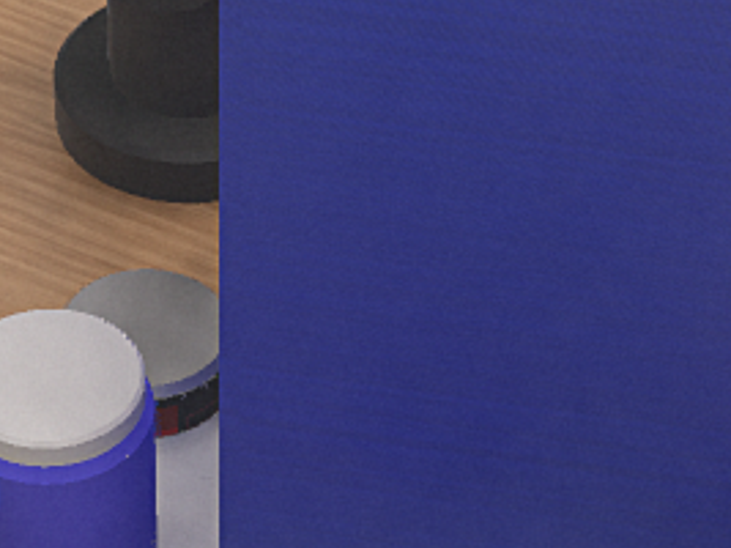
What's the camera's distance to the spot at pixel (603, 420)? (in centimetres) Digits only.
115.8

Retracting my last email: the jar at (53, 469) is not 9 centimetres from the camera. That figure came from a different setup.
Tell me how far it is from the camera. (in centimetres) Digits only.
127.2

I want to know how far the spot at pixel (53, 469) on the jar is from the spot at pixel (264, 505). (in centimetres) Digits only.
10.3

